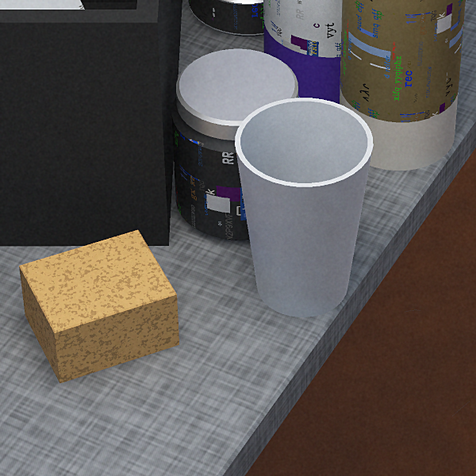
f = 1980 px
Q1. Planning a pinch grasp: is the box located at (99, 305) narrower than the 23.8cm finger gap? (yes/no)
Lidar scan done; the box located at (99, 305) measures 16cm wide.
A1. yes

